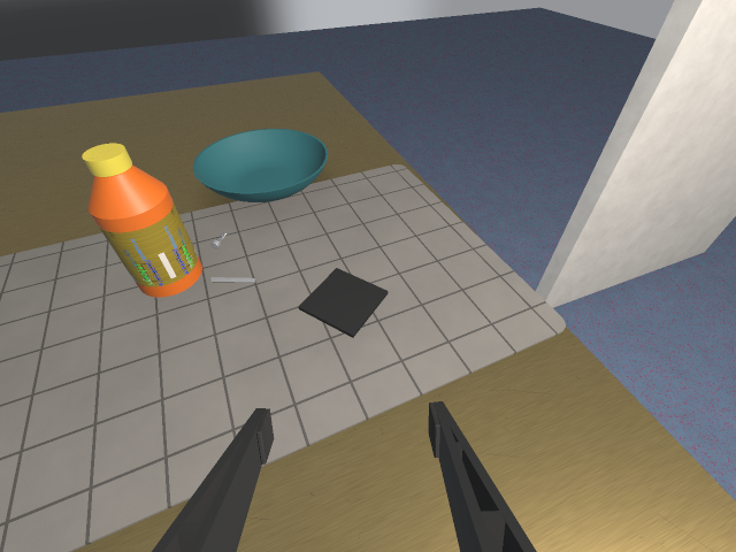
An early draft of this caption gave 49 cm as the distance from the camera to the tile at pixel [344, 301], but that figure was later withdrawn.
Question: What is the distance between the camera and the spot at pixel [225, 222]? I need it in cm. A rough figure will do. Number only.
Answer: 45

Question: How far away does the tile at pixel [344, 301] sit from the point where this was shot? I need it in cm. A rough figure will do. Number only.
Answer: 35

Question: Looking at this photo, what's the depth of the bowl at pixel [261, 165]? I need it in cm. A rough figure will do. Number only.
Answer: 53

